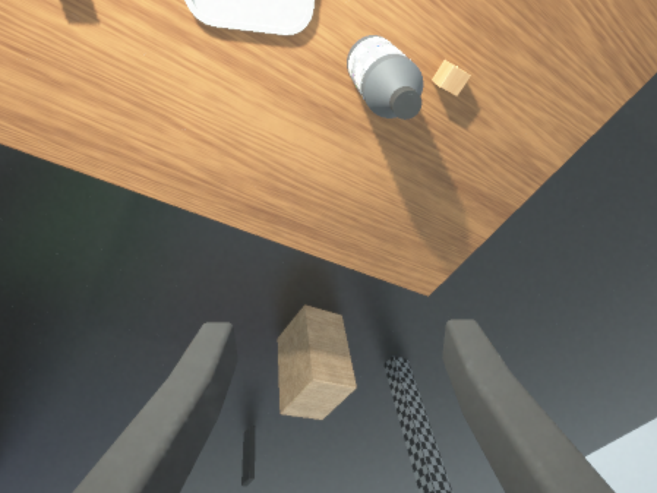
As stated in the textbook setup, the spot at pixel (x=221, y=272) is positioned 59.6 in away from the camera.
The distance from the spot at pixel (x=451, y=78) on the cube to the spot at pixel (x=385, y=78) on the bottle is 6.1 in.
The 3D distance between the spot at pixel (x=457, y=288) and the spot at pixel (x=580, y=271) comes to 25.5 in.
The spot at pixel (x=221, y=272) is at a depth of 59.6 in.
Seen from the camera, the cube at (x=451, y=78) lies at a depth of 18.5 in.
